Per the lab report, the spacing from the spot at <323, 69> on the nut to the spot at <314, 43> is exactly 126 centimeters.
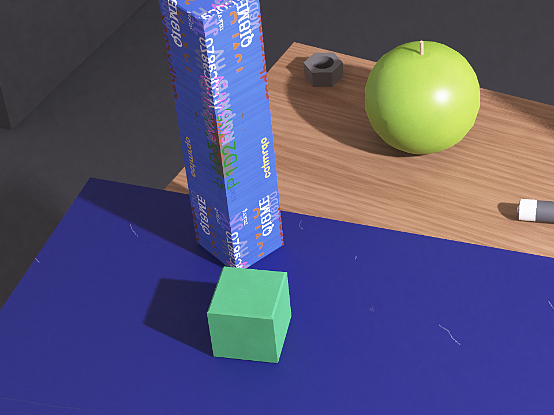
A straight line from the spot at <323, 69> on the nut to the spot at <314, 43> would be 126 centimeters long.
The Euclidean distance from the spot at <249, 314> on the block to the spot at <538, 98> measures 140 centimeters.
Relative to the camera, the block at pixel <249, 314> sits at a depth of 81 centimeters.
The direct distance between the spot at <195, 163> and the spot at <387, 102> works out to 15 centimeters.
